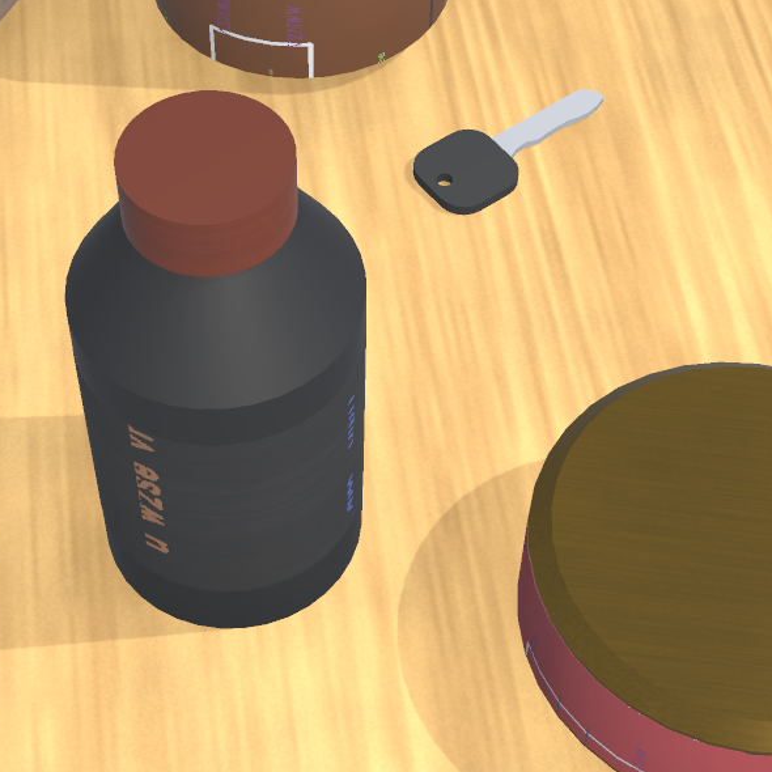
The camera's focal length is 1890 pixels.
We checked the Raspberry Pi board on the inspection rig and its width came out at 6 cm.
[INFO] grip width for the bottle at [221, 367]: 5.1 cm
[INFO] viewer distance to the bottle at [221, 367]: 31.8 cm
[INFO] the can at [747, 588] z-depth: 34.5 cm
